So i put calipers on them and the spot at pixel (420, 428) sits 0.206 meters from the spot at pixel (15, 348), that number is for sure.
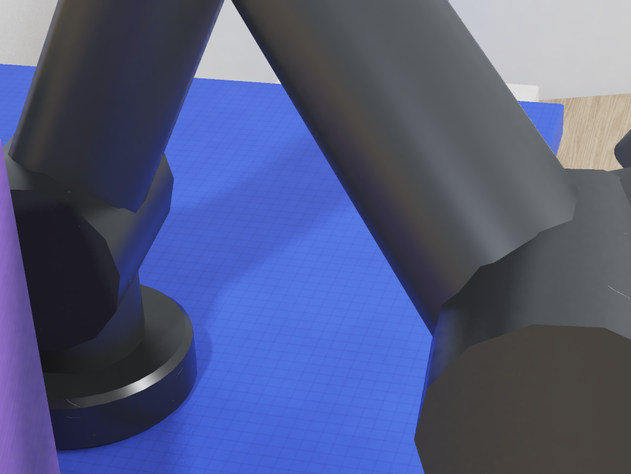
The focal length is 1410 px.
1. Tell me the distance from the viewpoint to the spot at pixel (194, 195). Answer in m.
approximately 0.942 meters
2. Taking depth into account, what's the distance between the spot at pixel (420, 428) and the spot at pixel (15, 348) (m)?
0.206 meters
